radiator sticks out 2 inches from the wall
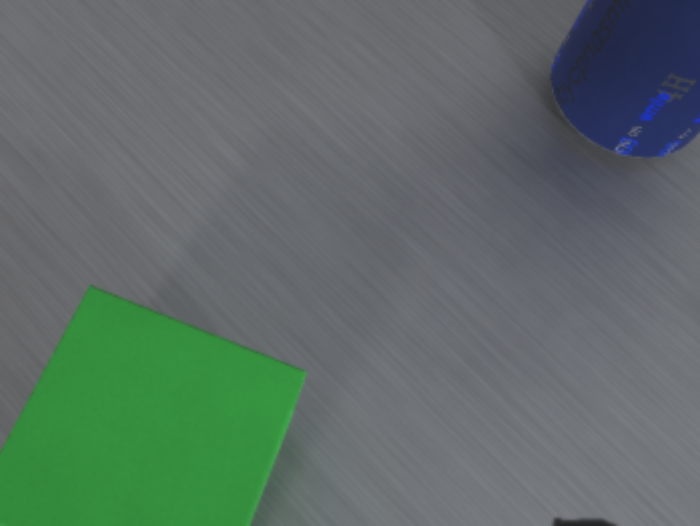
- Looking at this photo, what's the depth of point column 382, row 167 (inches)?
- roughly 10.3 inches
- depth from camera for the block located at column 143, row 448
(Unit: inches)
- roughly 6.7 inches
